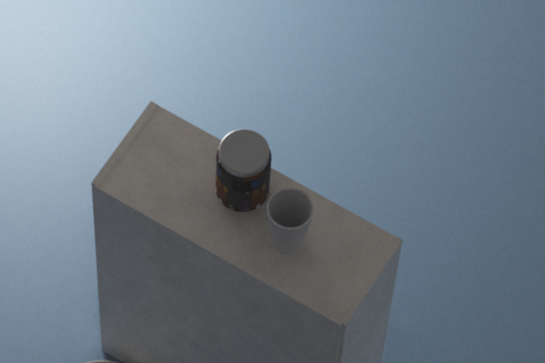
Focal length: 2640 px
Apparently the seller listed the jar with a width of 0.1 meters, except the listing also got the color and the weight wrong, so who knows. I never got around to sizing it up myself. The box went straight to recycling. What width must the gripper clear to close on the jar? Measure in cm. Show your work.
Depth ≈ 403.7 cm
Edge pixels: (216, 169), (270, 171)
Span in the image = √((270 − 216)² + (171 − 169)²) = 54 px
Actual span = depth × span in the image ÷ focal length = 403.7 × 54 ÷ 2640 = 8.3 cm
